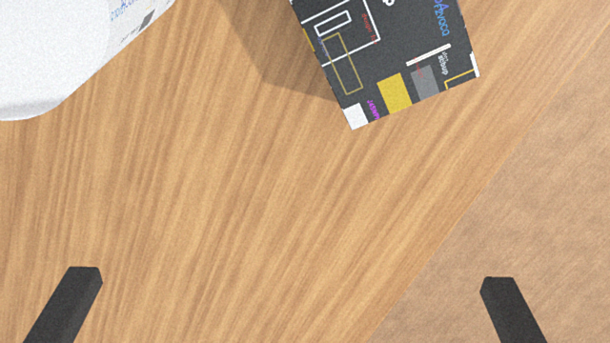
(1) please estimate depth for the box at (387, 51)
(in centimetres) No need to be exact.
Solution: Approx. 21 centimeters.
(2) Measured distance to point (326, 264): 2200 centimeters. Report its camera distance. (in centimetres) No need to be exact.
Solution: About 32 centimeters, going by the photo. Is 2200 centimeters a typo?
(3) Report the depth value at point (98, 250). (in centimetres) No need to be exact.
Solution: Approx. 32 centimeters.
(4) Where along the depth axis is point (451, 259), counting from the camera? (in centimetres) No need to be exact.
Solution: Approx. 128 centimeters.
